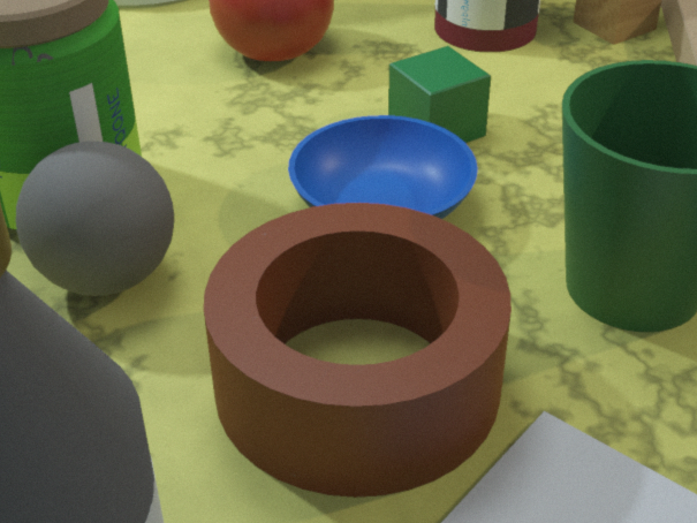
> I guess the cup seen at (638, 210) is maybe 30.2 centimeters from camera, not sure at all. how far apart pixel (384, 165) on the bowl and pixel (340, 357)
13.5 centimeters.
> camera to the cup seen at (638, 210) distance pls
39.7 centimeters.
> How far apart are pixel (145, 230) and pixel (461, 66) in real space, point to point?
20.2 centimeters.
